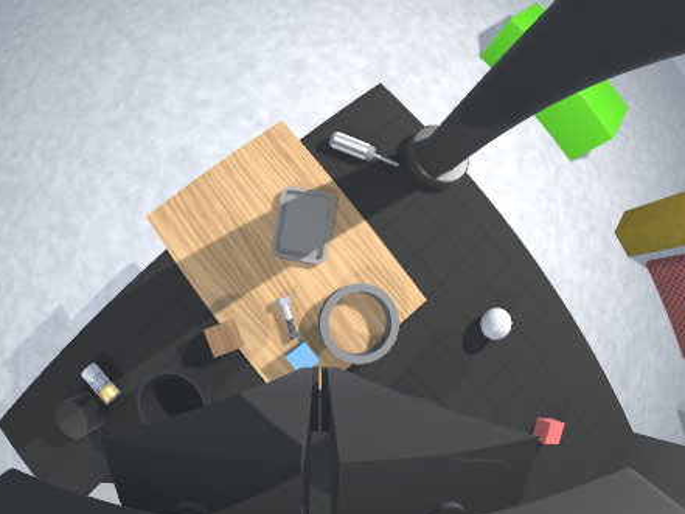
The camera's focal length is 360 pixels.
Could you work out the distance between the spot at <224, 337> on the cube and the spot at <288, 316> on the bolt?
~7.9 cm
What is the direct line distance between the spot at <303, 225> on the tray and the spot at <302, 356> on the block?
Straight line: 15.8 cm.
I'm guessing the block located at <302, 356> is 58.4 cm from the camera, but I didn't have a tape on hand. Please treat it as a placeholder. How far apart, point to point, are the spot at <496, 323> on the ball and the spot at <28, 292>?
About 162.4 cm, straight-line.
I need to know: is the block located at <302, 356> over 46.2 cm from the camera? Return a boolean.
False
